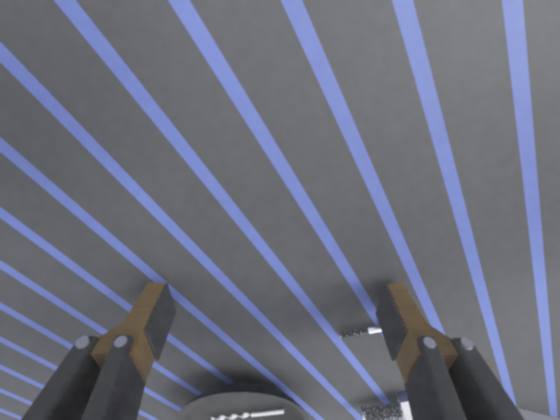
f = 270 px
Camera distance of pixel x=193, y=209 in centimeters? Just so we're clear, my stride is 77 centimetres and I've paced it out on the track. 11.8 centimetres
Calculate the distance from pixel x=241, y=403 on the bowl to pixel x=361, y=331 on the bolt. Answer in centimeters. 11.4 centimetres
